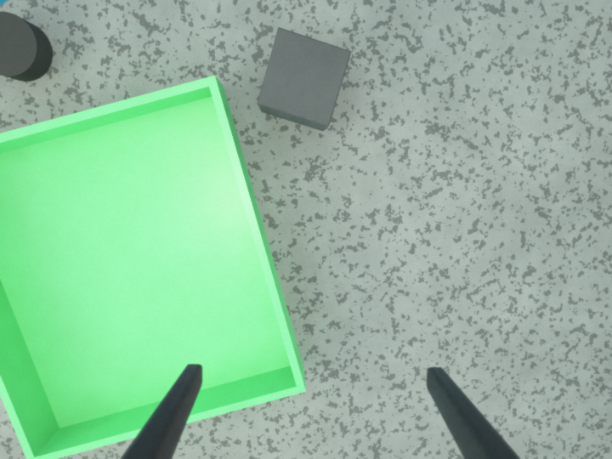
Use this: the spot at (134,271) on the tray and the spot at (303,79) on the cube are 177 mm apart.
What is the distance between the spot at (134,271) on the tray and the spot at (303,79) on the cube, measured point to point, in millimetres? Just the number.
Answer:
177
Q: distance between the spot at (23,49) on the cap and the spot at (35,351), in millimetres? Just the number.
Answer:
206
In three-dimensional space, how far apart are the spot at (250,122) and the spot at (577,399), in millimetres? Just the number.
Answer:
331
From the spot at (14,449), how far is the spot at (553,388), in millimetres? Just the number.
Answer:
418
